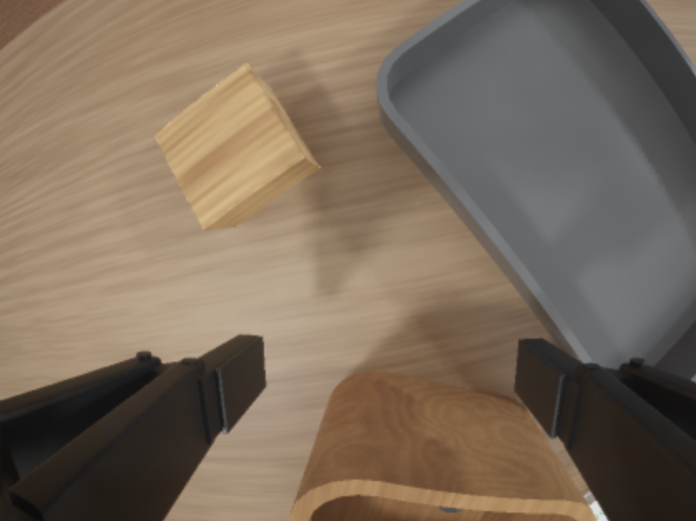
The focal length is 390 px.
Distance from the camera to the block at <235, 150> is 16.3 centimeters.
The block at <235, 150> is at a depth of 16.3 centimeters.
